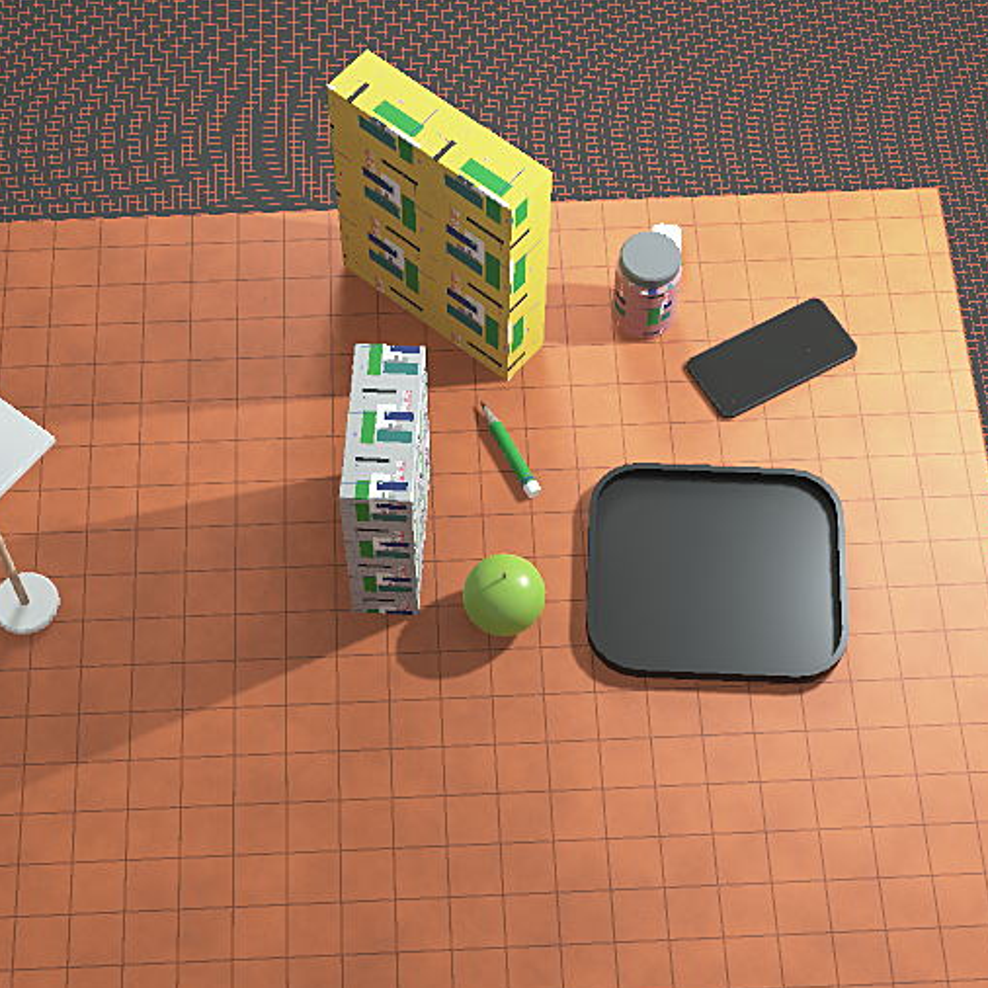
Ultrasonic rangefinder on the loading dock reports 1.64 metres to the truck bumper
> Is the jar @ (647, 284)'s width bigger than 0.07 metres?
nope
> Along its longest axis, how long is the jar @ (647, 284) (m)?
about 0.1 metres
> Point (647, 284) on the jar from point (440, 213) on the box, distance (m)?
about 0.22 metres
